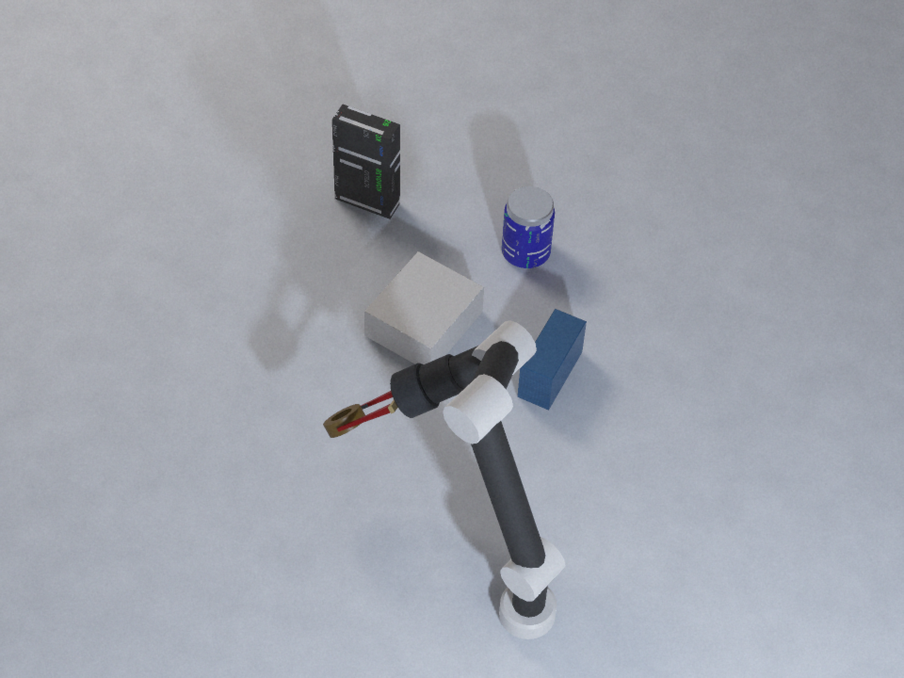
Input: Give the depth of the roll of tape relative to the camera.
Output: around 246 cm
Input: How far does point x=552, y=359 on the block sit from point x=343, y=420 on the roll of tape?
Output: around 34 cm
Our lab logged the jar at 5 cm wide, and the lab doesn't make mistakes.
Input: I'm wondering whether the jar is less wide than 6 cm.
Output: yep
